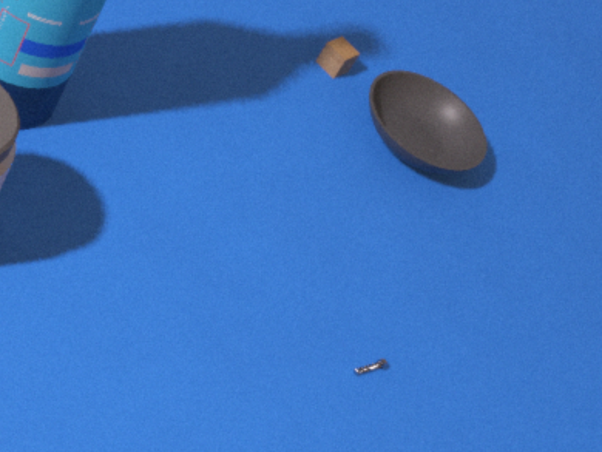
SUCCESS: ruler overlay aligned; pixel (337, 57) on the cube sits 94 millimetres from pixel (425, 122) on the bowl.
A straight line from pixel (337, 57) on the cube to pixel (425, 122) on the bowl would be 94 millimetres long.
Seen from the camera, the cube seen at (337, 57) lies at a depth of 1115 millimetres.
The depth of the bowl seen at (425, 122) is 1137 millimetres.
